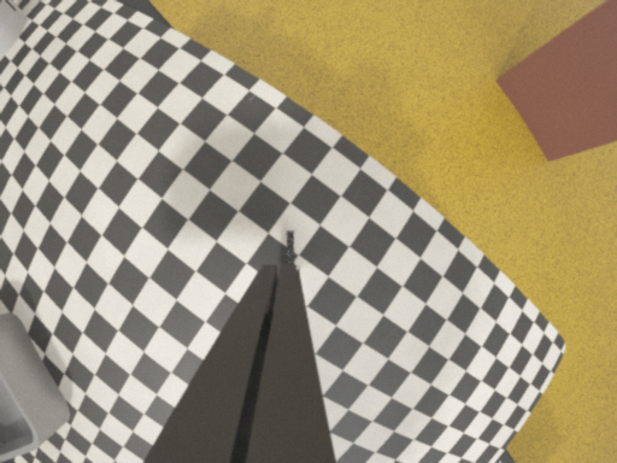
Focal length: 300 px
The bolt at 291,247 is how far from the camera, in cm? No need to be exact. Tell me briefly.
Somewhere near 12cm.
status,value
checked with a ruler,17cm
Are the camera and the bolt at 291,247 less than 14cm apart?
Nope
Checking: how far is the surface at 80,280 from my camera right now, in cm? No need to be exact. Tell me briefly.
16cm.
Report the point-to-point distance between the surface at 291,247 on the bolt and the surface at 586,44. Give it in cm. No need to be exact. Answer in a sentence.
It comes to 150cm.
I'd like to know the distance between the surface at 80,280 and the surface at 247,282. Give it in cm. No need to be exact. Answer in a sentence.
It comes to 12cm.
